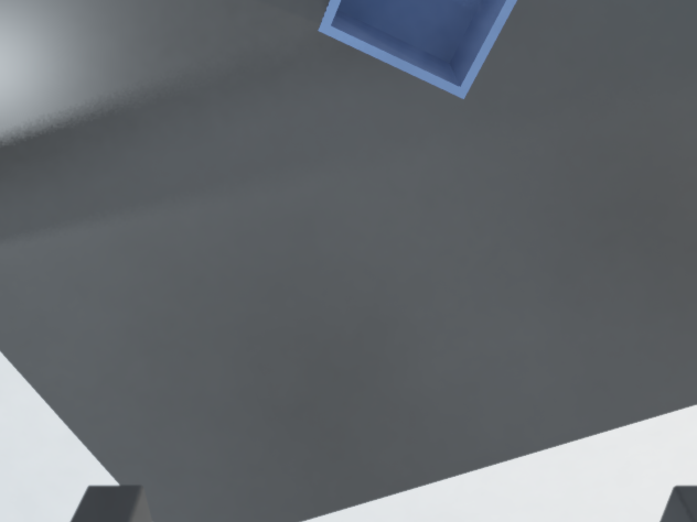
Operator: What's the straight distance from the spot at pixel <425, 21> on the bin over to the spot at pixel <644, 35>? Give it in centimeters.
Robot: 14.1
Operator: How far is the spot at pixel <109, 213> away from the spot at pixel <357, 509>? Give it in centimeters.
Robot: 123.5
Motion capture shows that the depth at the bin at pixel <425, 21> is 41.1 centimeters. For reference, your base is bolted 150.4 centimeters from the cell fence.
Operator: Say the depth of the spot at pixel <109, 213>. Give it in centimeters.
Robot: 48.6
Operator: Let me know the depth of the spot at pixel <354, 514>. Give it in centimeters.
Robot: 152.6
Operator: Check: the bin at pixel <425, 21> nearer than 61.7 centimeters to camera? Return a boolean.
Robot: True
